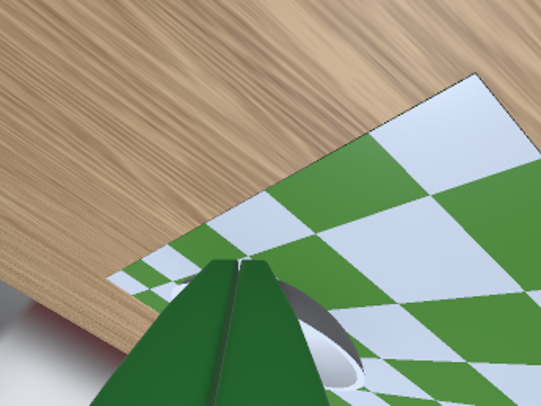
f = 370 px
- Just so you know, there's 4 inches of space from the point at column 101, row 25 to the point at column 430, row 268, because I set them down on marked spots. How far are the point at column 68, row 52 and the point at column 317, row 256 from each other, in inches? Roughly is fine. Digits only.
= 4
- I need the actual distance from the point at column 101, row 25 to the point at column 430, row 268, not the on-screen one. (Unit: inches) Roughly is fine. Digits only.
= 4
